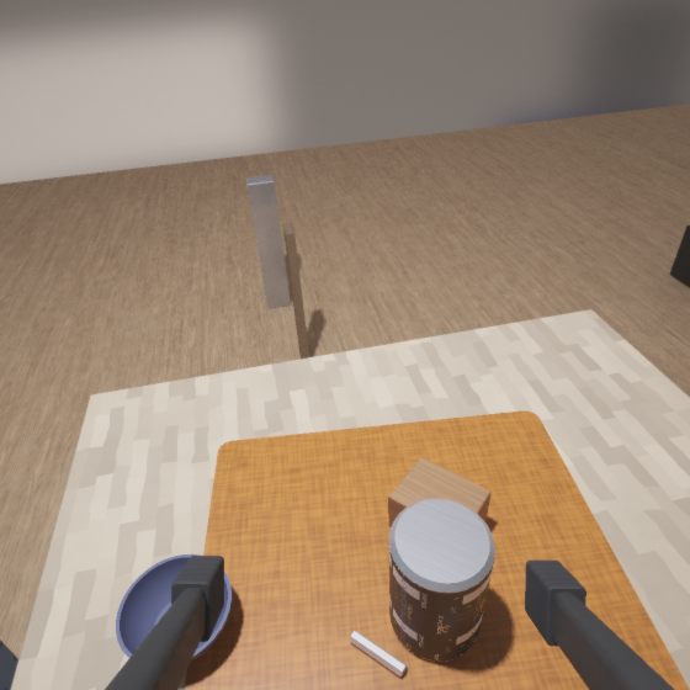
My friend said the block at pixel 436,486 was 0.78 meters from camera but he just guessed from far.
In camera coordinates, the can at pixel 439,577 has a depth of 0.347 meters.
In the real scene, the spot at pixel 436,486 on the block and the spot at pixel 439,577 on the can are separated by 0.14 meters, point to point.
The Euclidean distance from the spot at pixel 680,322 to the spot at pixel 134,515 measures 2.36 meters.
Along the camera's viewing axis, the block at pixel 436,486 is 0.483 meters out.
